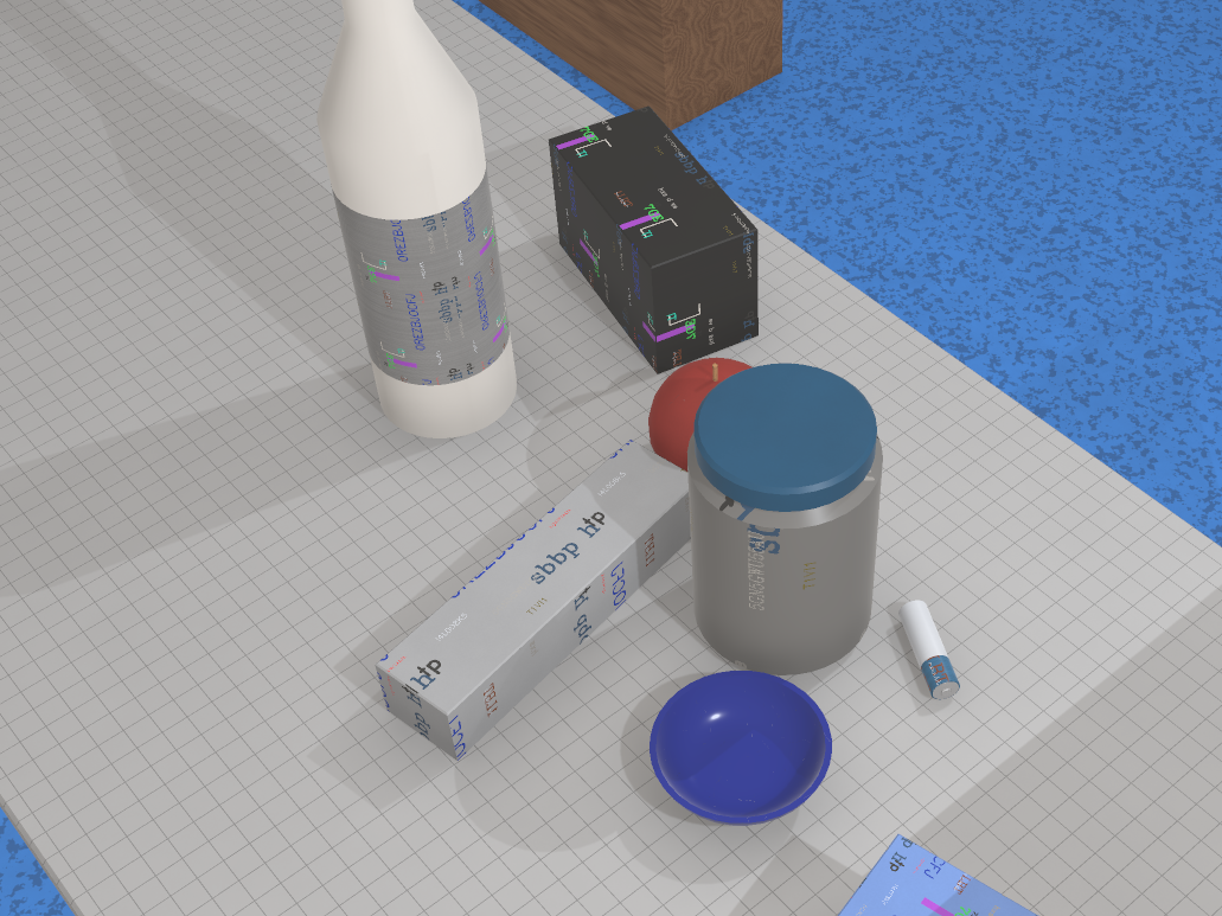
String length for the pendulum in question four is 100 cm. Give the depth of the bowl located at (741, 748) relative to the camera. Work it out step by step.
Real size ~ 8.1 cm
Endpoints: (650, 748), (831, 748)
Size in the image = 831 - 650 = 181 px
Focal length ~ 1770 px
Distance = focal length * real size / size in the image = 1770 * 8.1 / 181 = 79.2 cm
